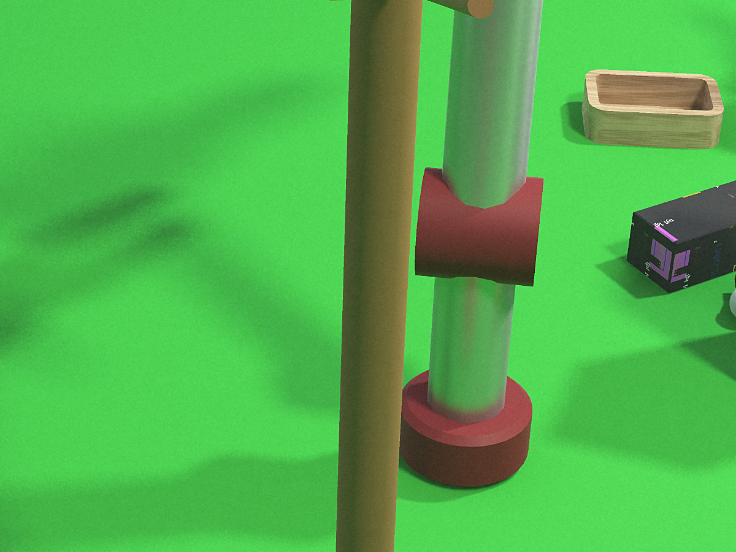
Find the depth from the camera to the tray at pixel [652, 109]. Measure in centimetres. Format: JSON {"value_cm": 124.7}
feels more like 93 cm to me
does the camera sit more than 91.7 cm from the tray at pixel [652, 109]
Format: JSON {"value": true}
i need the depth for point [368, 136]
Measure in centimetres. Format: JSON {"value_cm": 59}
